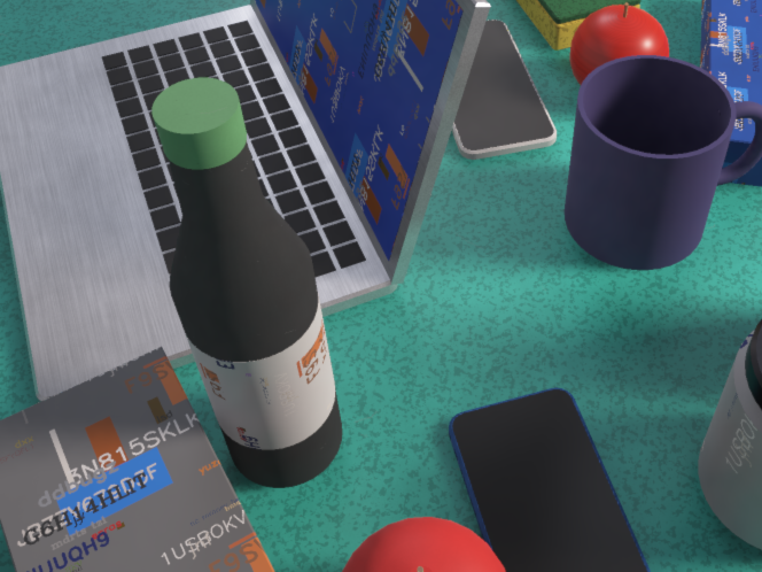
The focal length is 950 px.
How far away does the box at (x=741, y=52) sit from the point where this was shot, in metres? around 0.661 m
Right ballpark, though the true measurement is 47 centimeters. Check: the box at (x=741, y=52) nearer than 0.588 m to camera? yes
